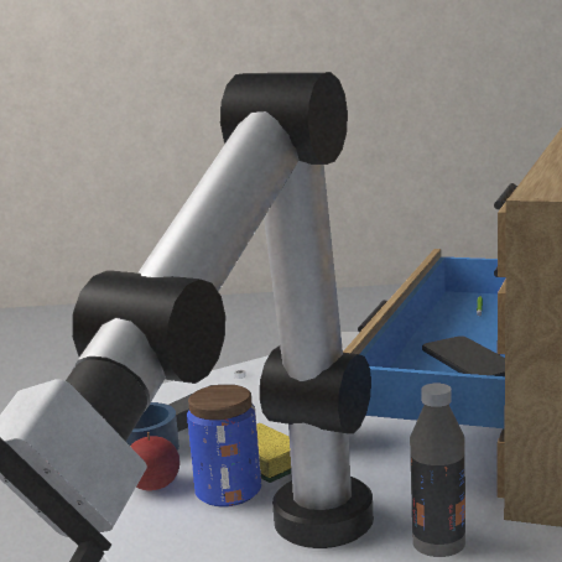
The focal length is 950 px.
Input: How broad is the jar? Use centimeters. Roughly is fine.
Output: 8
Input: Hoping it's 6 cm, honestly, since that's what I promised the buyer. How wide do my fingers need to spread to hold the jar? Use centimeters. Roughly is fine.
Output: 8
